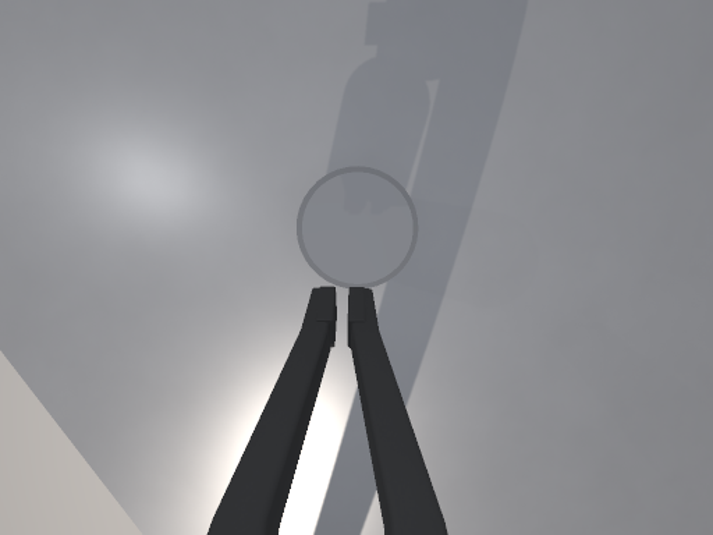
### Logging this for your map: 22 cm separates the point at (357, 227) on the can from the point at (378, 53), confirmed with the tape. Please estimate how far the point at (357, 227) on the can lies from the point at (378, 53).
Measured in 3D, the distance from the point at (357, 227) on the can to the point at (378, 53) is 22 cm.

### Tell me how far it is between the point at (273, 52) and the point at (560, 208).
Straight-line distance, the point at (273, 52) to the point at (560, 208): 34.9 cm.

